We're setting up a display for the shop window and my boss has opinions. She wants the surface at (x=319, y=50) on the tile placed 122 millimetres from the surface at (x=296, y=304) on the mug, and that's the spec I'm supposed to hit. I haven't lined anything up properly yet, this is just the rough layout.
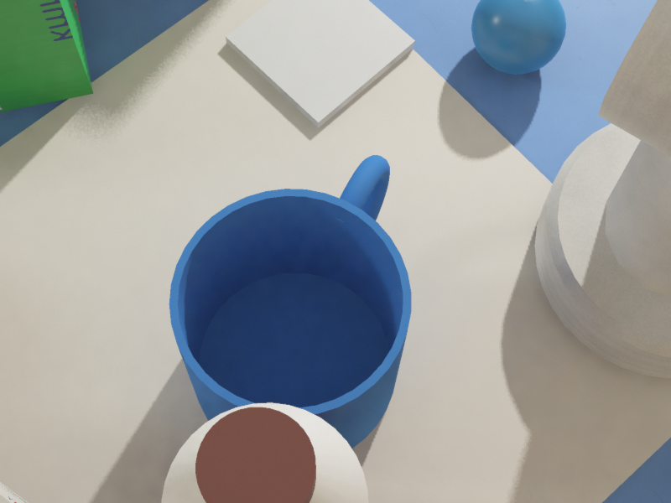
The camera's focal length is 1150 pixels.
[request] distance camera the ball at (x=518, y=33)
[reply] 506 millimetres.
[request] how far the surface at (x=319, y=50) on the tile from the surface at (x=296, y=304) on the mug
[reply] 125 millimetres.
